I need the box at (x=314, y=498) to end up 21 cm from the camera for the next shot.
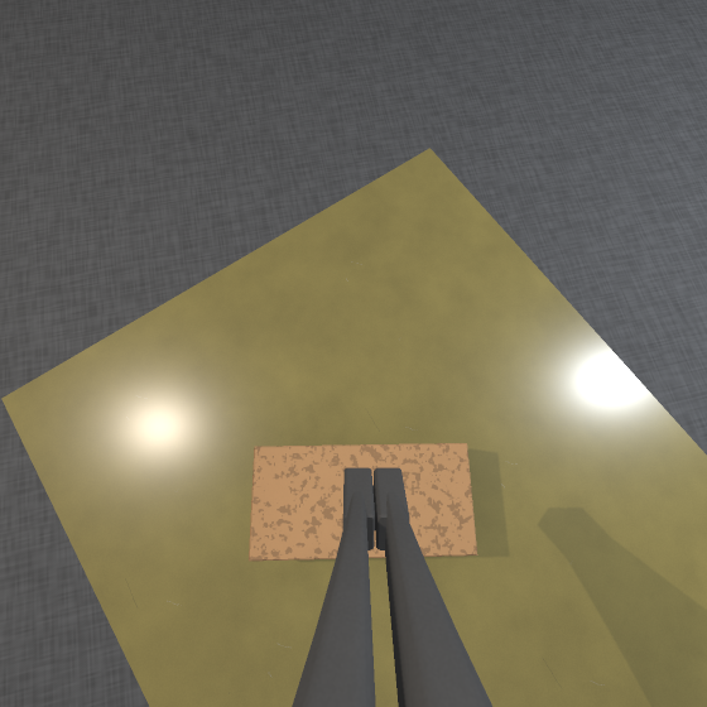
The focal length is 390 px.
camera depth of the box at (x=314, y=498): 22 cm
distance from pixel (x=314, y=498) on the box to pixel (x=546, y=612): 16 cm
